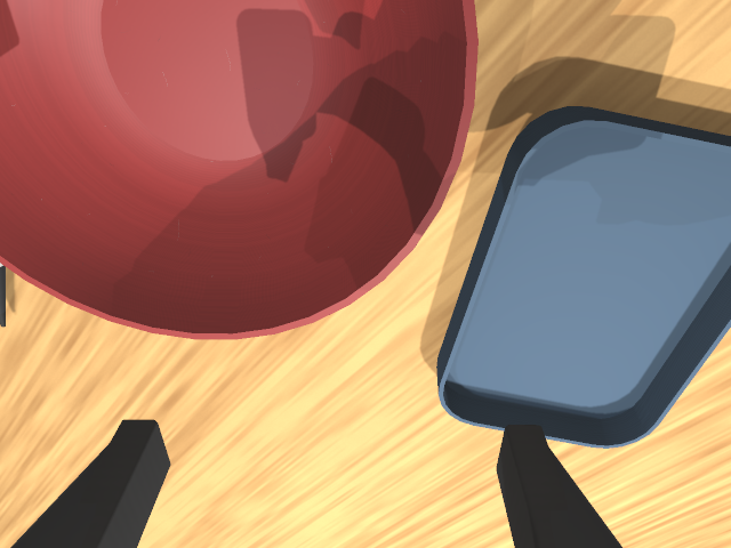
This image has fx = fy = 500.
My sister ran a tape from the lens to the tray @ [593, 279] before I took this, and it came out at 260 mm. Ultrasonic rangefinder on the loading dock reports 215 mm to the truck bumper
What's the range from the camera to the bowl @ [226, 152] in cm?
23.7 cm.
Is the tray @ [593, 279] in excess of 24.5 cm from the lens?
Yes.
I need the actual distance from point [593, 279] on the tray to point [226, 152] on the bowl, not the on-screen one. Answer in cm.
19.5 cm.
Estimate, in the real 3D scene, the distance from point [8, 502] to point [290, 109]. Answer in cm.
42.4 cm.
